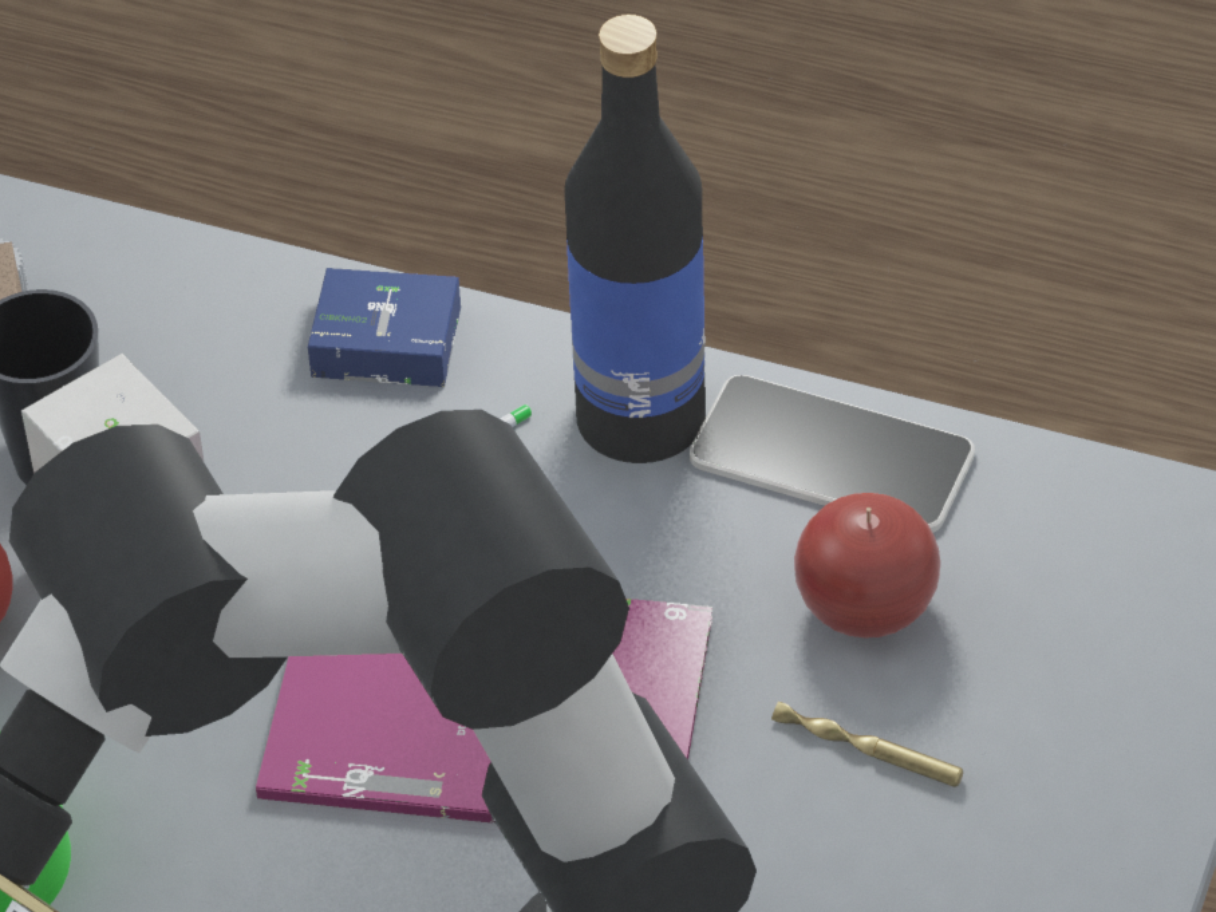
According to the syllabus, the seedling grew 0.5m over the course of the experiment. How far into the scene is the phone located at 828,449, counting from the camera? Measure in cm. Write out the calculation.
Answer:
Actual size ≈ 15.4 cm
Edge pixels: (706, 417), (958, 489)
Apparent size = √((958 - 706)² + (489 - 417)²) = 262 px
Focal length ≈ 4130 px
Depth = focal length · actual size / apparent size = 4130 · 15.4 / 262 = 242.8 cm
